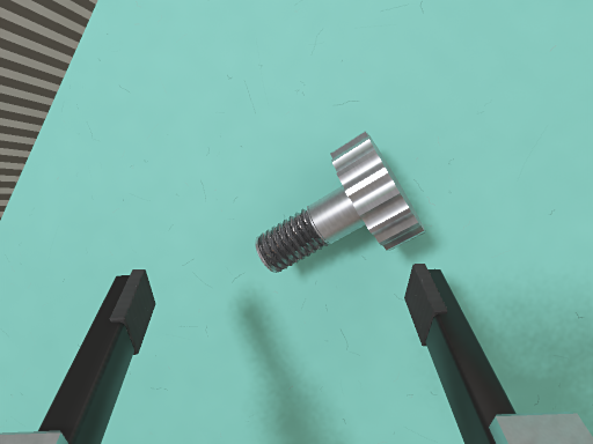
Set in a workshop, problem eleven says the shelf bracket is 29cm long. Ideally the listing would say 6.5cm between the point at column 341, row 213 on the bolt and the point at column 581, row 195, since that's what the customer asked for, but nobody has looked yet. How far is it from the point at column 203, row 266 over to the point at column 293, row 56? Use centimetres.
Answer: 12.3
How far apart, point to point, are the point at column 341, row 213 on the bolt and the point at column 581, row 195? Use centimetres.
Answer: 9.8
